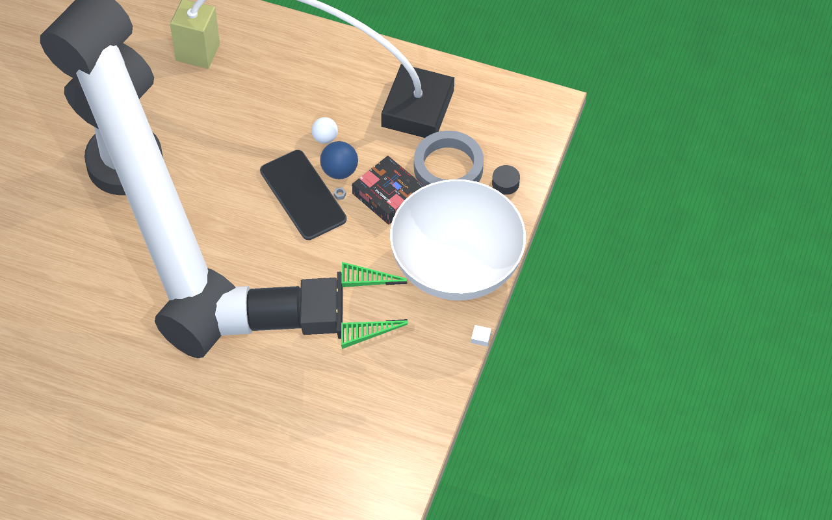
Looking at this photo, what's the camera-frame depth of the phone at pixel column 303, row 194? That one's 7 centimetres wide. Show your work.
Physical size = 7.0 cm (given)
Edge pixels: (283, 207), (322, 181)
Size in pixels = √((322 - 283)² + (207 - 181)²) = 47 px
Focal length ≈ 1940 px
Depth = focal length × physical size / size in pixels = 1940 × 7.0 / 47 = 288.9 cm
